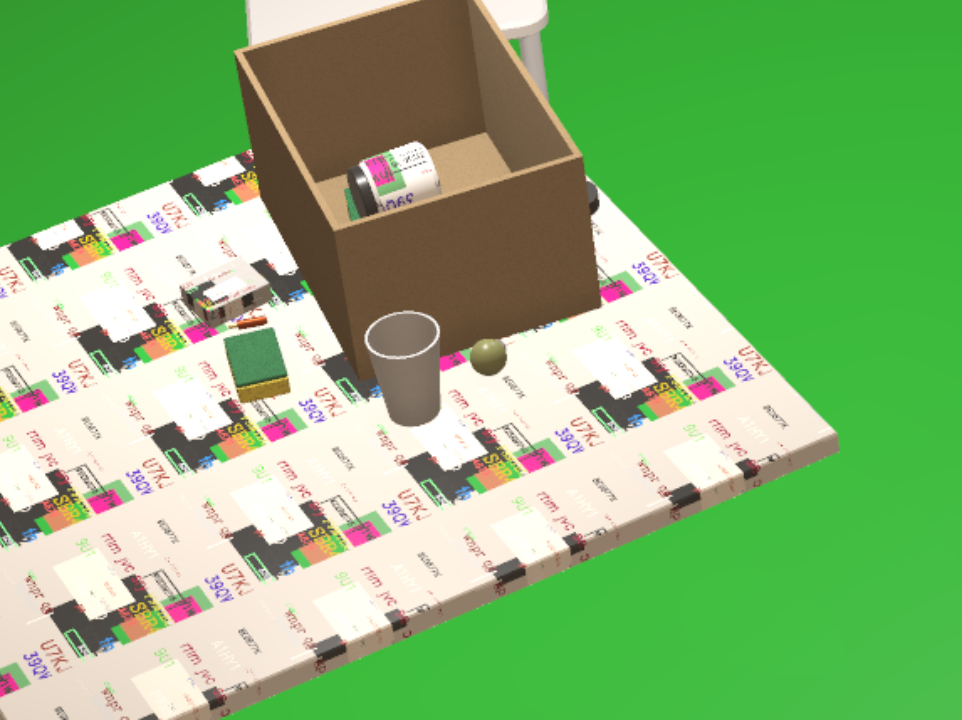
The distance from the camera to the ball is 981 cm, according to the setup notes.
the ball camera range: 981 cm.
